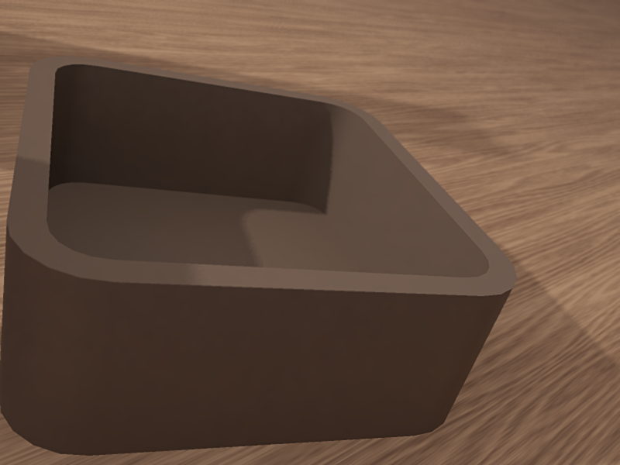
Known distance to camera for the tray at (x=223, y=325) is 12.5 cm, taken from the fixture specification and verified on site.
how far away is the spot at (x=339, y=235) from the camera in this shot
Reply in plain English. The depth is 23.9 cm.
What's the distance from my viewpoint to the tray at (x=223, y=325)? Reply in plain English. Using the given value, 12.5 cm.
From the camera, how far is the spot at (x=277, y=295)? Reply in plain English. That's 12.5 cm.
